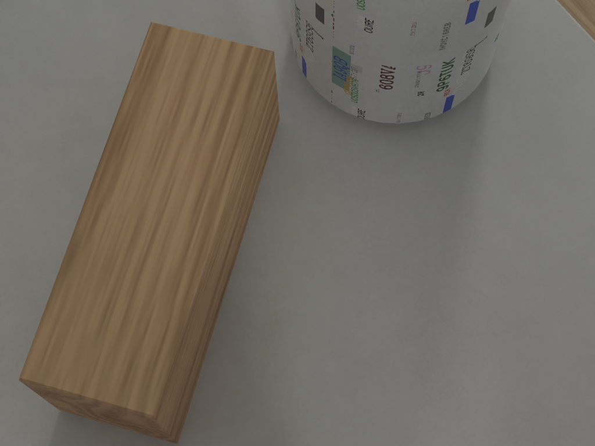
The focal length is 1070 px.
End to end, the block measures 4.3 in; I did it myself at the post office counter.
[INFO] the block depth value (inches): 10.8
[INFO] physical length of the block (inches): 4.3
